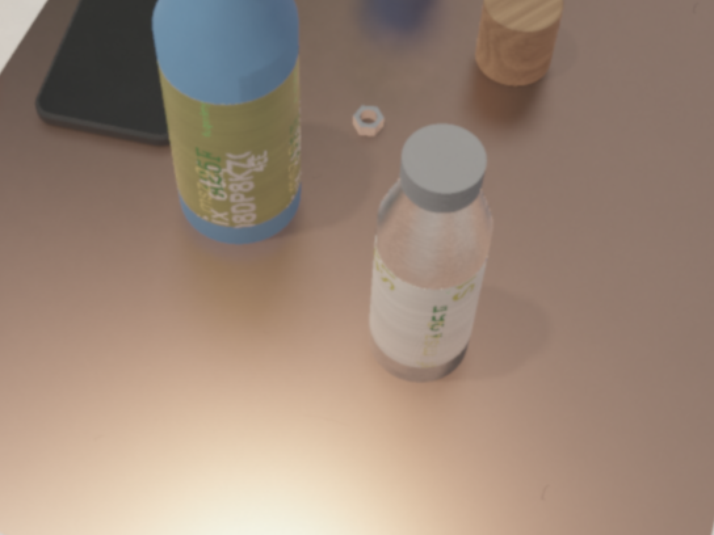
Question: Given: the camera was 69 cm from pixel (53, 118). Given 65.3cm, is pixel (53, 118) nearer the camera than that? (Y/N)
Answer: N.

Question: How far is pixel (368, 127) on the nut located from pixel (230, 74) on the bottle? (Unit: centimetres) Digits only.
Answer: 15.7

